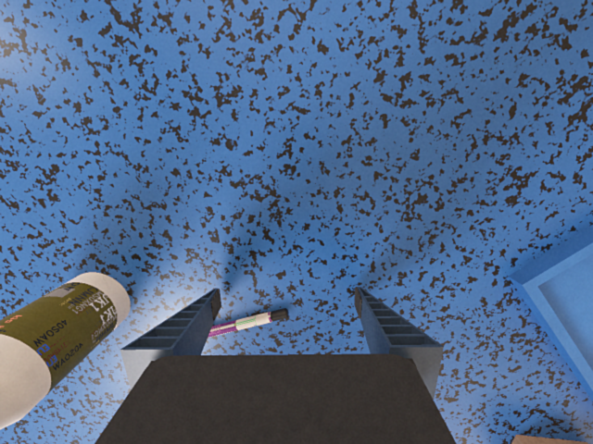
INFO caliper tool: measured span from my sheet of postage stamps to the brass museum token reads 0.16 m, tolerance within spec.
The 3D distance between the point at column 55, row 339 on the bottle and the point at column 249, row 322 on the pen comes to 0.11 m.
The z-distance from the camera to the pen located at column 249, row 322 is 0.2 m.
